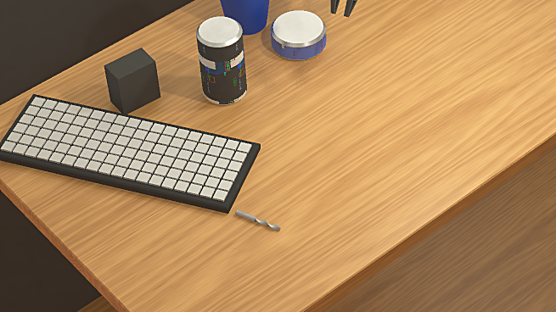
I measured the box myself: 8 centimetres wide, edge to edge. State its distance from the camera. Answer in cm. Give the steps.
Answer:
Physical size ≈ 8.0 cm (given)
Endpoints: (109, 92), (156, 69)
Size in pixels = √((156 - 109)² + (92 - 69)²) = 52 px
Focal length ≈ 1350 px
Distance = focal length × physical size / size in pixels = 1350 × 8.0 / 52 = 207.7 cm
